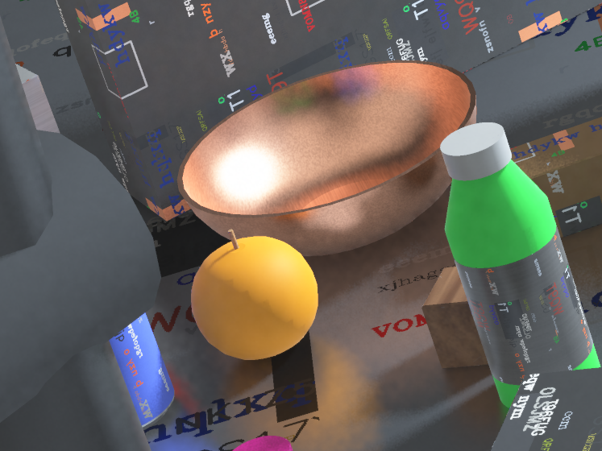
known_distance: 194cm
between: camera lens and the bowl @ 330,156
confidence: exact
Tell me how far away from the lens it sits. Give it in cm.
194
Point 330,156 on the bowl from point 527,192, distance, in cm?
33
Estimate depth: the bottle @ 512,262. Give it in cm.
162
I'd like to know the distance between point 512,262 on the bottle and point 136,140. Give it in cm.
37
